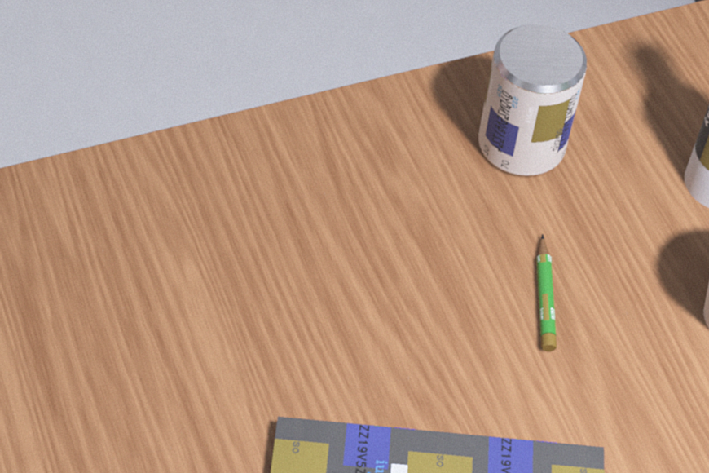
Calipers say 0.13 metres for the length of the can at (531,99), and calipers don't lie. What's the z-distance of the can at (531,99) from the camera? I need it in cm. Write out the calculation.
True size ≈ 13.0 cm (your figure)
Edges: (511, 173), (548, 26)
Size in the image = √((548 - 511)² + (173 - 26)²) = 152 px
Focal length ≈ 1590 px
Distance = focal length × true size / size in the image = 1590 × 13.0 / 152 = 136.0 cm
